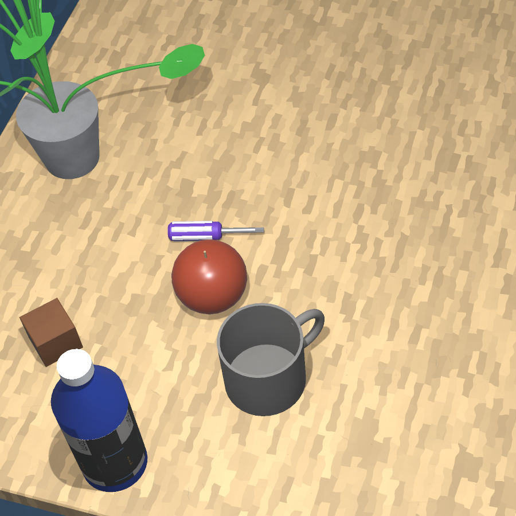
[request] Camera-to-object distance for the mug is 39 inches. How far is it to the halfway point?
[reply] 19.5 inches
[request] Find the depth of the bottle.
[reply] About 32.4 inches
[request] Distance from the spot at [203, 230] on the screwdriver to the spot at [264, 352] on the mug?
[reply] About 5.5 inches
